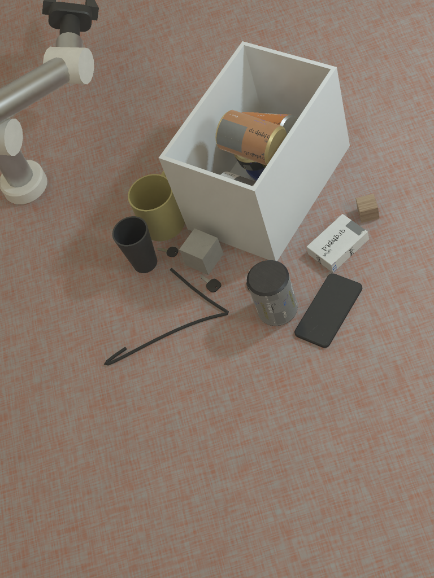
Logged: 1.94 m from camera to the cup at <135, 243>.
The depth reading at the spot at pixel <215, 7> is 2.4 m.
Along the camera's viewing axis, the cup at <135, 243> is 1.94 m out.
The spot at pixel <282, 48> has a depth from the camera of 2.28 m.
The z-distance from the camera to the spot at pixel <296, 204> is 1.97 m.
